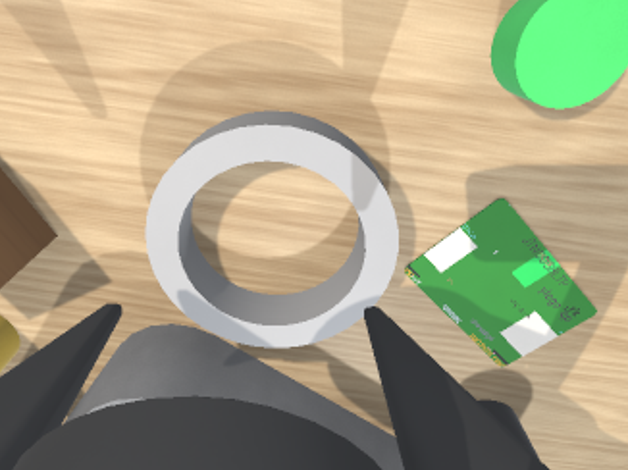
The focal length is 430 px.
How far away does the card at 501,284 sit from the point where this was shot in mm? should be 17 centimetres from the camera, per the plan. 211
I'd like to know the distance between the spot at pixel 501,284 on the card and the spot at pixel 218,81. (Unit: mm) 157
